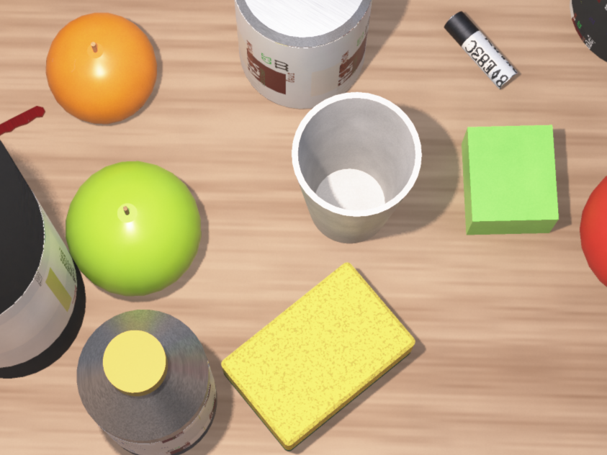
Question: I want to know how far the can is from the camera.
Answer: The can is at a depth of 0.806 metres.

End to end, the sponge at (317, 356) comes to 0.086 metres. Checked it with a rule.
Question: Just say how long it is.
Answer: Along its longest axis, the sponge at (317, 356) measures 0.086 metres.

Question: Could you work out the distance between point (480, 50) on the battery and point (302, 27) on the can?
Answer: Measured point to point, point (480, 50) on the battery and point (302, 27) on the can are 0.134 metres apart.

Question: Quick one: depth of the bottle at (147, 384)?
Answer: Measured from the camera, the bottle at (147, 384) is 0.688 metres away.

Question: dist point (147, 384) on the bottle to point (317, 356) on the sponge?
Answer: The distance from point (147, 384) on the bottle to point (317, 356) on the sponge is 0.127 metres.

